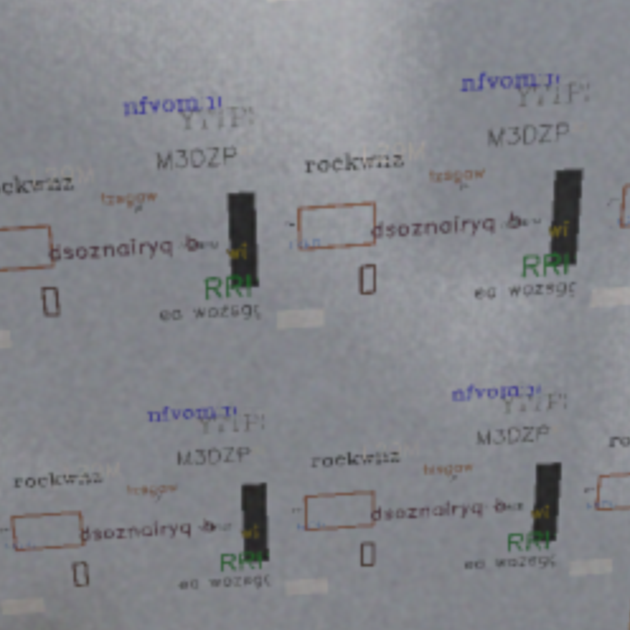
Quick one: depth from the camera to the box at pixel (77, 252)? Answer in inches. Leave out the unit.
7

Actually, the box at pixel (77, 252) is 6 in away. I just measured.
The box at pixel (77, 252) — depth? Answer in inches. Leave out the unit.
6

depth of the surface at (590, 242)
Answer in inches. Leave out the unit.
6

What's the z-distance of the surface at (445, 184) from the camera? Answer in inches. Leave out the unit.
6

